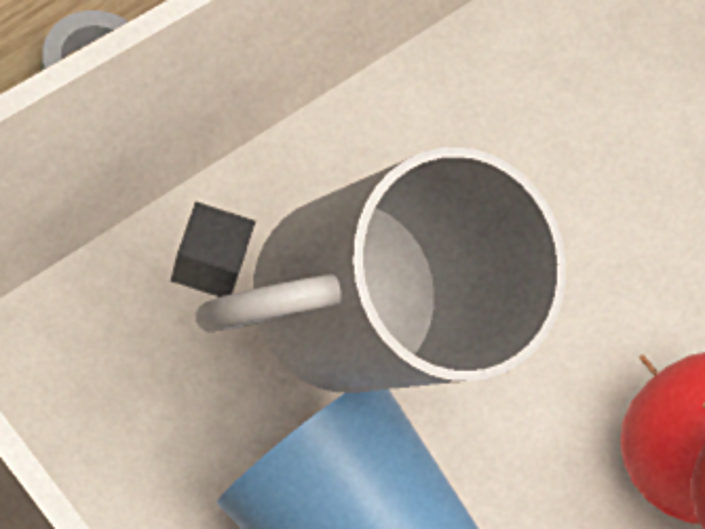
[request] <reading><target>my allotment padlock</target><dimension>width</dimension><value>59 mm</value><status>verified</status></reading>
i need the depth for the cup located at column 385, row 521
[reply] Estimated at 553 mm.
